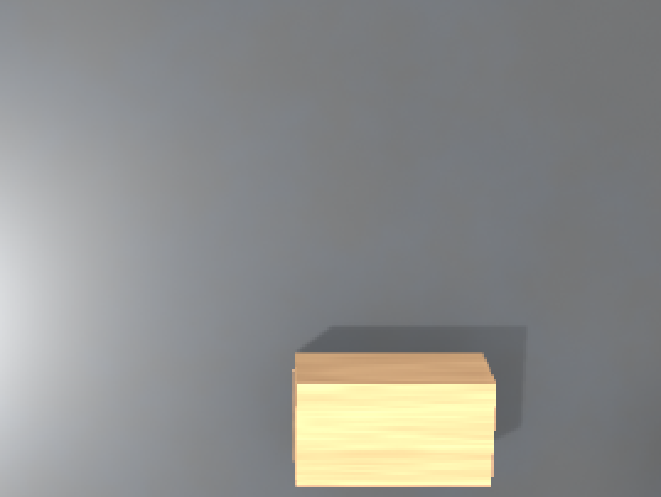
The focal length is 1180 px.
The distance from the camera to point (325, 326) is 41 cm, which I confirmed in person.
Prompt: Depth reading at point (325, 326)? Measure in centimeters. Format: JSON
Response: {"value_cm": 41}

